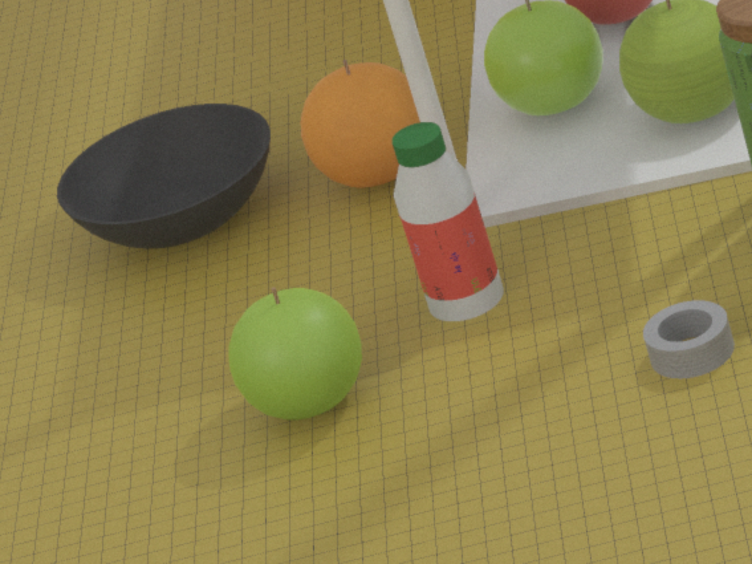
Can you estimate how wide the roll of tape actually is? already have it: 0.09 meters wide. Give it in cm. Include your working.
Real size ≈ 9.0 cm (your figure)
No estimate is needed, so the answer is 9.0 cm.
